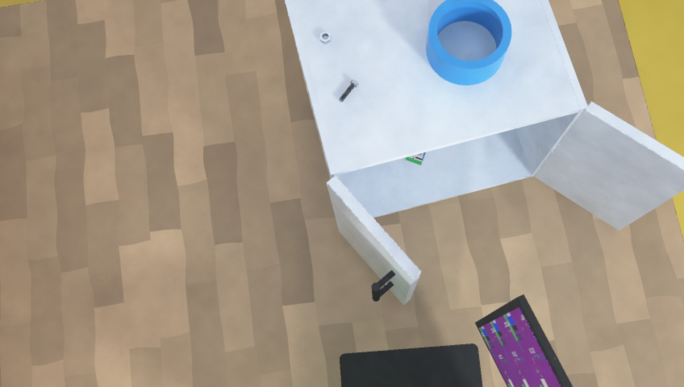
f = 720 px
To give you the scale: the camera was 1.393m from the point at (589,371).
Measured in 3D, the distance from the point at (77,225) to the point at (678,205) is 1.867m.
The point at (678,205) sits 2.365m from the camera.
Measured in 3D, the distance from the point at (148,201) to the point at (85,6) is 0.497m.
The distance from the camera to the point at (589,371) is 1.393m.
